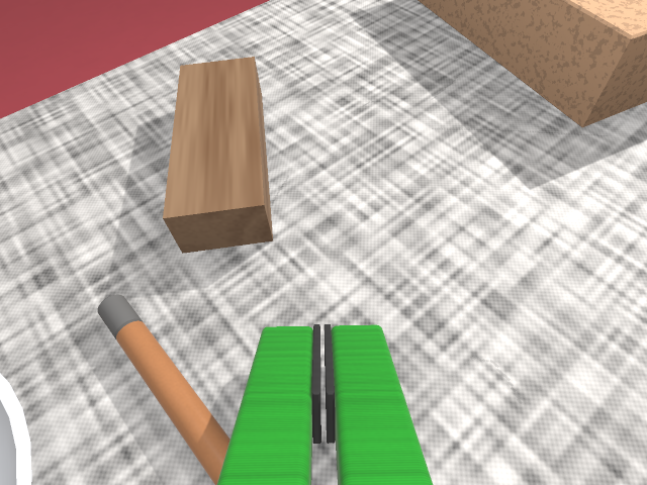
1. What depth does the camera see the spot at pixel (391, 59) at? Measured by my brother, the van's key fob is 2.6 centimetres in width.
~20.6 centimetres.
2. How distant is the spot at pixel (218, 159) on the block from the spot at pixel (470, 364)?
~10 centimetres.
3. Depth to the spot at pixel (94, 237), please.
~15.1 centimetres.
